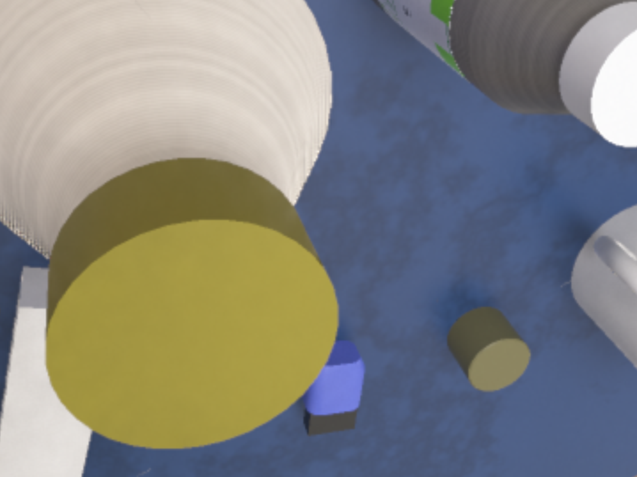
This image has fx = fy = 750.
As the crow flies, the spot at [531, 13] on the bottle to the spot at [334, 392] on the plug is 21.9 cm.
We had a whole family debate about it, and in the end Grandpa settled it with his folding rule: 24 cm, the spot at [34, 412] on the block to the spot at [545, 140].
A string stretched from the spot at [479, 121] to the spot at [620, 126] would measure 14.9 cm.
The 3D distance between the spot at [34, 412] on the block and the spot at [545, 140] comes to 24 cm.
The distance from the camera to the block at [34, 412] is 29.7 cm.
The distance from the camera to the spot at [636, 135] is 16.7 cm.
